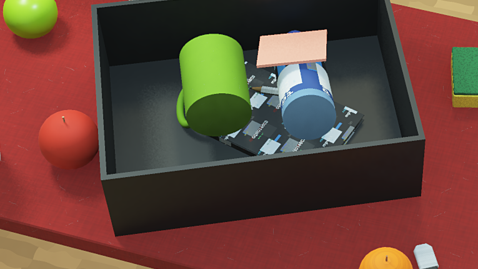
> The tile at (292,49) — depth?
170 cm.
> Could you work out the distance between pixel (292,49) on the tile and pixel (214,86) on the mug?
12 cm.
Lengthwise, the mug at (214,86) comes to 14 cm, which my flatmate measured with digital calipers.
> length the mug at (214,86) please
14 cm.
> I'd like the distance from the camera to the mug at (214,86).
170 cm.
